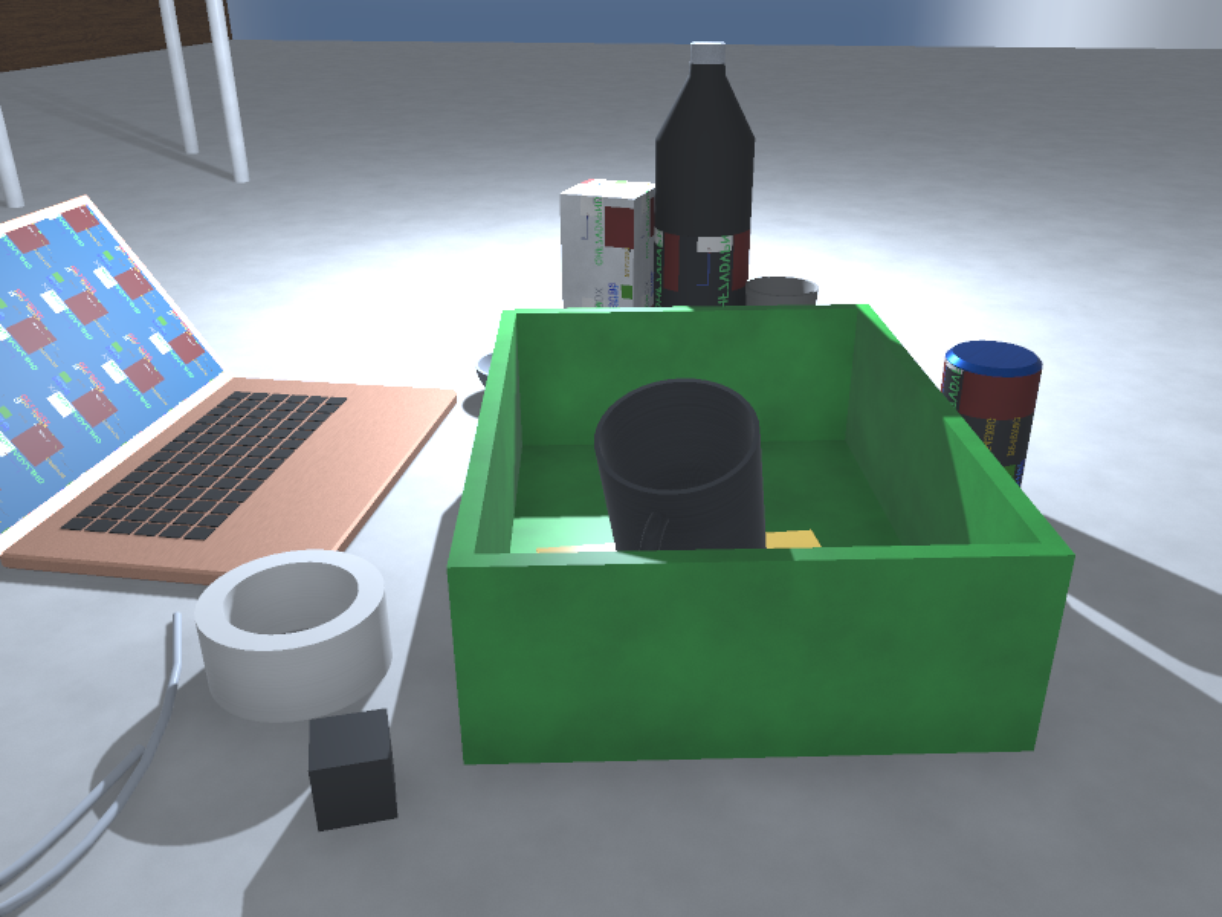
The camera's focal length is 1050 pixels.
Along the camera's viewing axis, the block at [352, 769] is 49.8 cm out.
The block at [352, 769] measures 3.9 cm across.
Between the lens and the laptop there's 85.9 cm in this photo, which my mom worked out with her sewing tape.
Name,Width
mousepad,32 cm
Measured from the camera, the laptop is 85.9 cm away.
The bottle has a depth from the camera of 85.3 cm.
